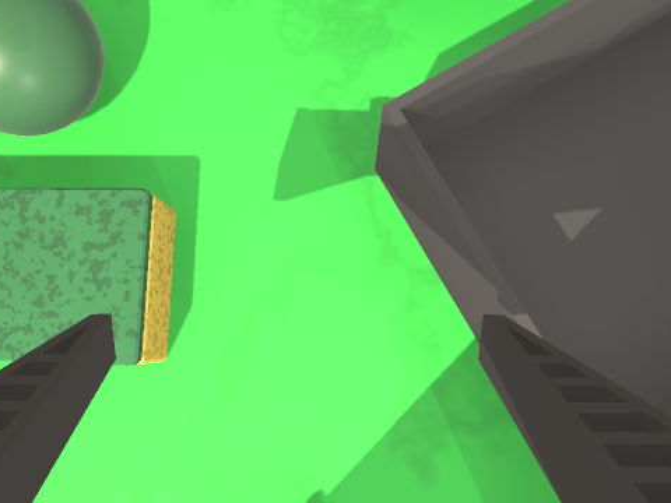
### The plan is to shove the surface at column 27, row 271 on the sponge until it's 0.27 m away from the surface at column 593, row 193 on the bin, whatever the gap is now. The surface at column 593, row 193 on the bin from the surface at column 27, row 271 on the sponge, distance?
0.228 m

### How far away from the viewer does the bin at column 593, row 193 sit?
0.246 m

